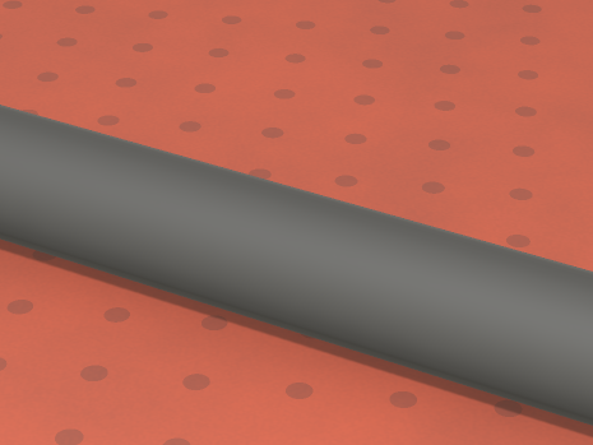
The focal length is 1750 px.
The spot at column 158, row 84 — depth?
approximately 40.3 centimeters

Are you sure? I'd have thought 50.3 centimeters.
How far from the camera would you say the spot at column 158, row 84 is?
approximately 40.3 centimeters

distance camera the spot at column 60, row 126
approximately 33.3 centimeters

